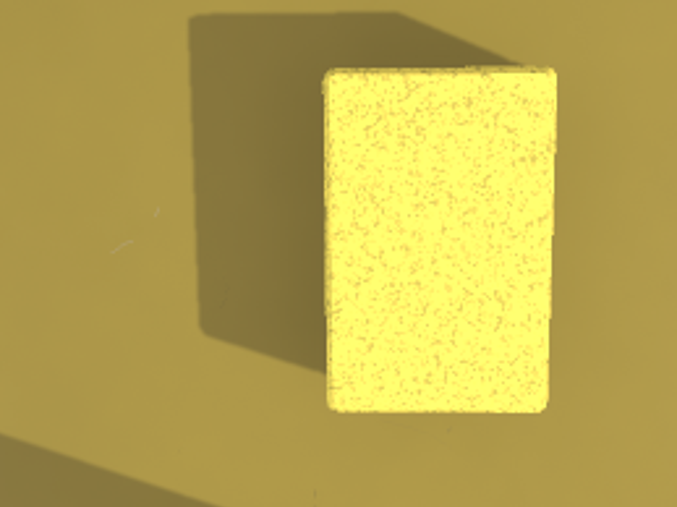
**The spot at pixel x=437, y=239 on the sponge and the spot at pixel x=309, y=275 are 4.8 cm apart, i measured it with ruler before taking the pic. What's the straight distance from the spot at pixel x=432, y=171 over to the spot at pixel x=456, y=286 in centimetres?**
2.9

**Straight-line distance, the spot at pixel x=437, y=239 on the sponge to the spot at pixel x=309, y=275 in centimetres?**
4.8

